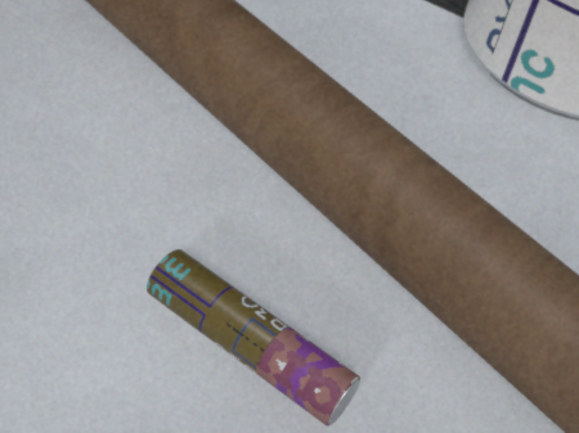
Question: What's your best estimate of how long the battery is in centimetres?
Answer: 4.4cm

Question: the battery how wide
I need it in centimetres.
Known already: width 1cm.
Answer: 1cm

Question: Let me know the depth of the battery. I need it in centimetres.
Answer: 16cm

